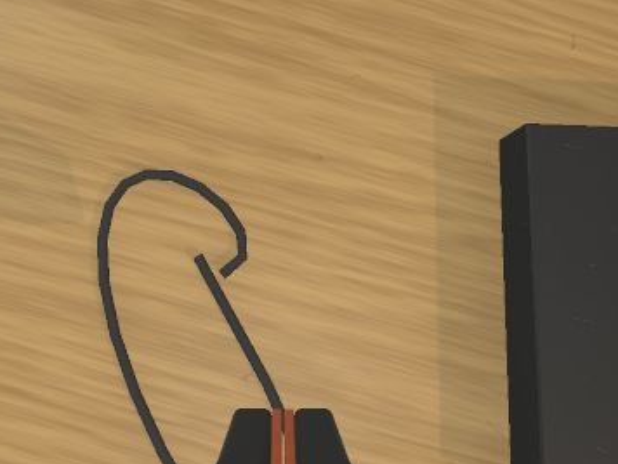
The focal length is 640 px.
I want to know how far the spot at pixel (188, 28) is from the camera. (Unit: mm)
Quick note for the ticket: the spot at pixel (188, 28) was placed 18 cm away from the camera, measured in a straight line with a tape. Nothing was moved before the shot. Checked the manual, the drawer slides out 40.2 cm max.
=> 180 mm
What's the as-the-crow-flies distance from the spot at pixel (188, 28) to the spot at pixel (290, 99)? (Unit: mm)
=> 36 mm
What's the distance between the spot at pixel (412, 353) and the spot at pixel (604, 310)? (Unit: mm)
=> 49 mm
